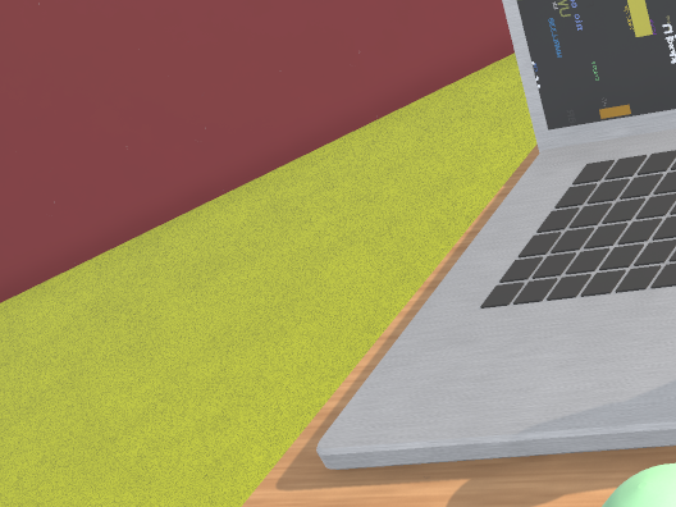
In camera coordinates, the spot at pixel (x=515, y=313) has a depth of 4.2 feet.
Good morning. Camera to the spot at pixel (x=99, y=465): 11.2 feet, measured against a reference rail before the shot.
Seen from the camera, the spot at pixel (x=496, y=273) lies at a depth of 4.4 feet.
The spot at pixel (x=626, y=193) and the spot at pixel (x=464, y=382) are 0.4 feet apart.
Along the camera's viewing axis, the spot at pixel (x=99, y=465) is 11.2 feet out.
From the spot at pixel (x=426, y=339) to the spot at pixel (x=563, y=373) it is 0.3 feet.
